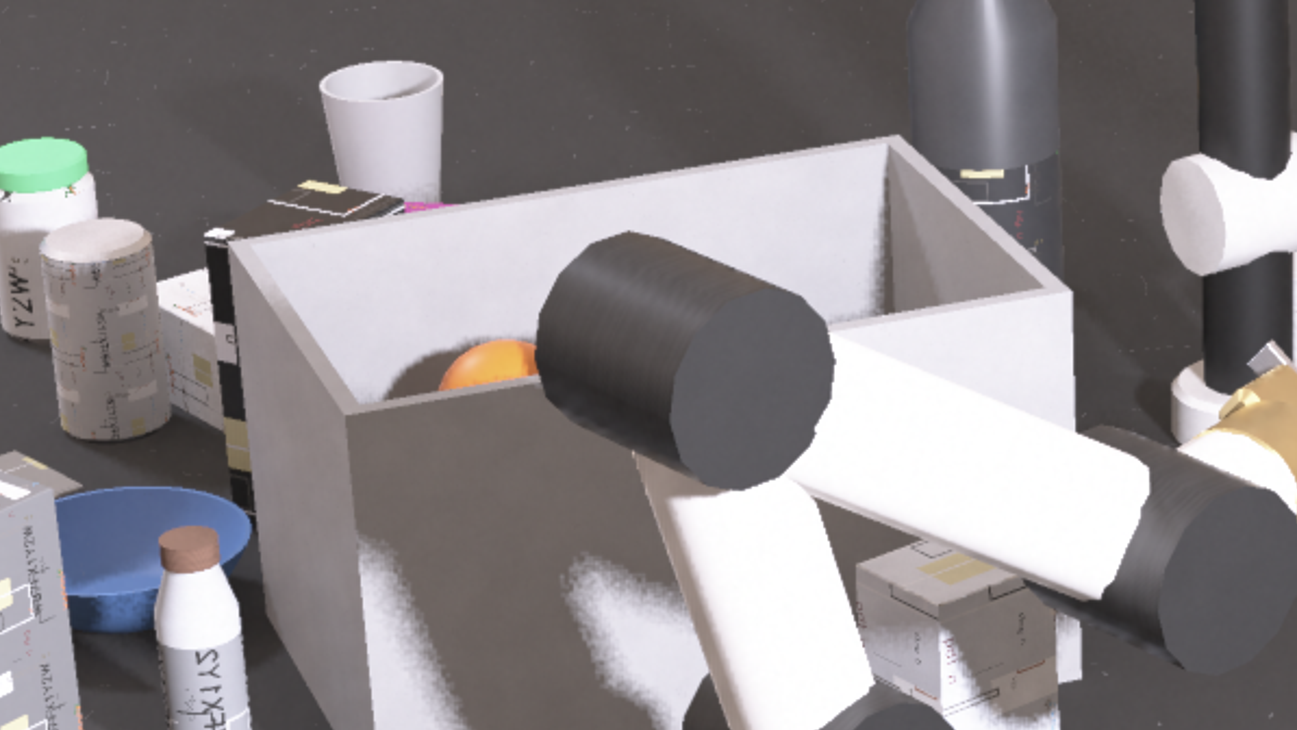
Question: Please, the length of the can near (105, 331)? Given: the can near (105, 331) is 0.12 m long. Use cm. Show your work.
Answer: Physical size: about 12.0 cm (given)
Answer: 12.0 cm
